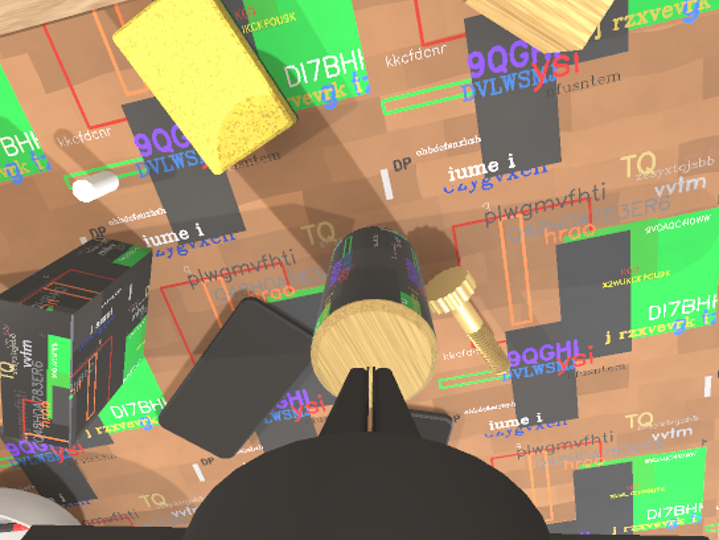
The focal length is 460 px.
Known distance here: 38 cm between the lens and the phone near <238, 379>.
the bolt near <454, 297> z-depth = 31.1 cm
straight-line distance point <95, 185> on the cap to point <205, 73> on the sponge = 10.5 cm
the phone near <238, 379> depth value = 38 cm
